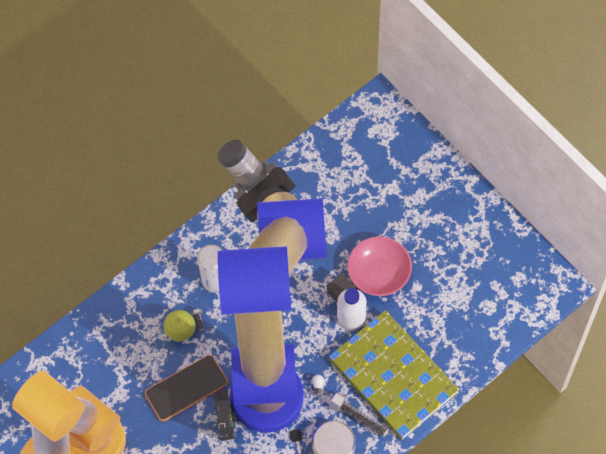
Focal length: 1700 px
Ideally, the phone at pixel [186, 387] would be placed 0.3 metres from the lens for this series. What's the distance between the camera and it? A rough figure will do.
3.4 metres
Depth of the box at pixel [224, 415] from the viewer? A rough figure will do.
3.3 metres
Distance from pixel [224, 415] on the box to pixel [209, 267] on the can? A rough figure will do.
0.3 metres
